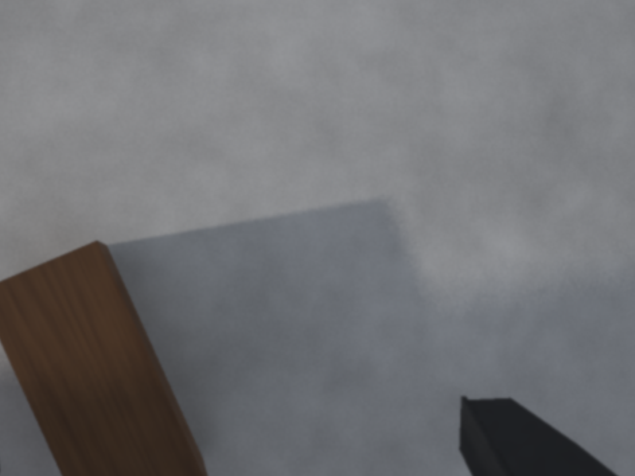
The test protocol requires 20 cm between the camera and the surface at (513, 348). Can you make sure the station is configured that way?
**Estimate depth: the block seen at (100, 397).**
approx. 18.5 cm

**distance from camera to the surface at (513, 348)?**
approx. 26.9 cm

